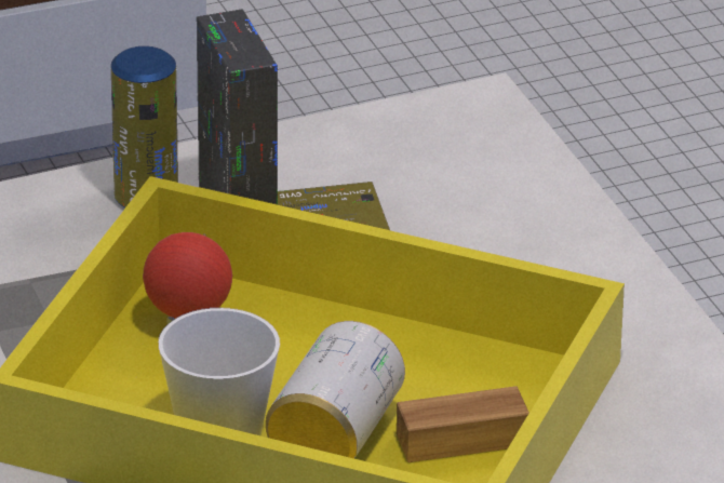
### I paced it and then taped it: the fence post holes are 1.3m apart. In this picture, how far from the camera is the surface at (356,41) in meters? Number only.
5.07

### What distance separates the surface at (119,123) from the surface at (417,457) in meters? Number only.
0.43

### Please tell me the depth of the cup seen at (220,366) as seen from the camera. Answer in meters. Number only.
3.34

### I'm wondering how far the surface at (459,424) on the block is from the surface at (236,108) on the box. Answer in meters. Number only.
0.33

